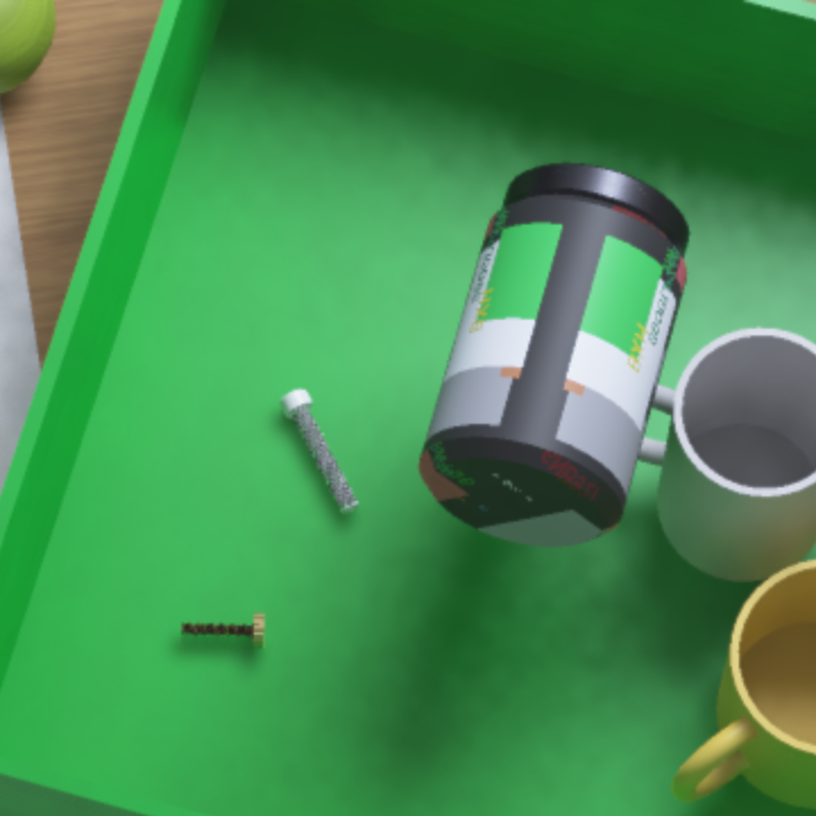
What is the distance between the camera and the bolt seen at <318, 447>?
I'd say 212 centimetres.
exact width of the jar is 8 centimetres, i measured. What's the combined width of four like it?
Going by the figure you gave, it's 32 centimetres.
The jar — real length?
15 centimetres.
